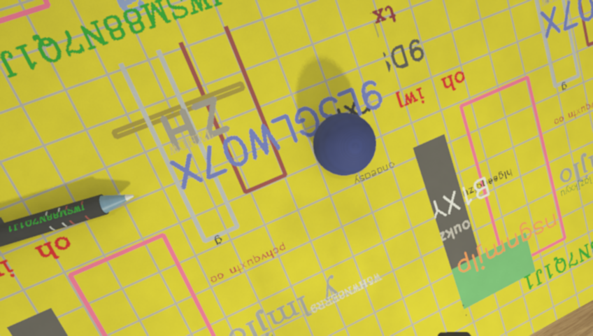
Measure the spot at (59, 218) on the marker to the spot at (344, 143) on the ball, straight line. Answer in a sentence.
The segment joining the spot at (59, 218) on the marker and the spot at (344, 143) on the ball has a length of 18.2 cm.
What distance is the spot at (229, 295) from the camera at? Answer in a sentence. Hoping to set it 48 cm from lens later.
In camera coordinates, the spot at (229, 295) has a depth of 25.4 cm.
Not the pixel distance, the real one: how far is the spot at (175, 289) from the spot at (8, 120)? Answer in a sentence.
Taking depth into account, the spot at (175, 289) and the spot at (8, 120) are 15.2 cm apart.
